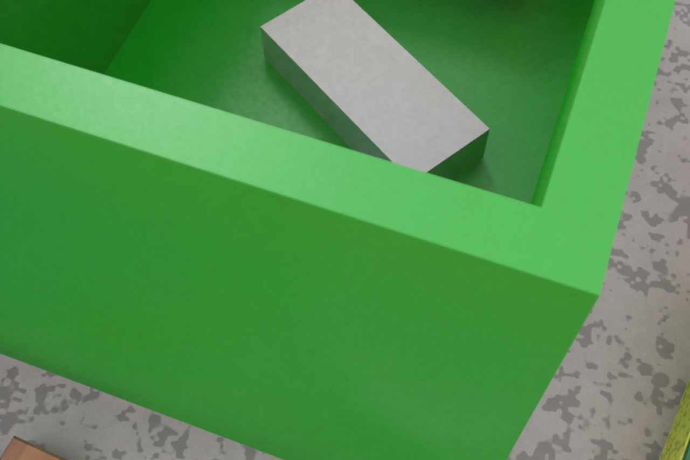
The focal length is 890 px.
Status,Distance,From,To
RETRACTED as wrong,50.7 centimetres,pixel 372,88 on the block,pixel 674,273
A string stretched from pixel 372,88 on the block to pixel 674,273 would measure 12.8 centimetres.
